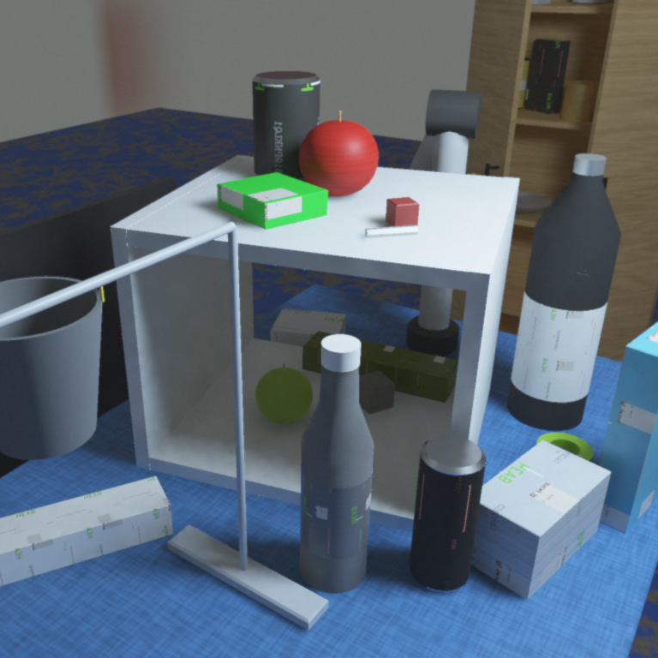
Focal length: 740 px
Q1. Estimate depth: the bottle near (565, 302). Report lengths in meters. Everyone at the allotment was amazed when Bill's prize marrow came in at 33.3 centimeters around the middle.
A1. roughly 0.796 metres

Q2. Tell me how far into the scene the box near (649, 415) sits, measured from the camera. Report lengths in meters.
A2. roughly 0.654 metres

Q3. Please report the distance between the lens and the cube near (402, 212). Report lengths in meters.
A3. roughly 0.673 metres

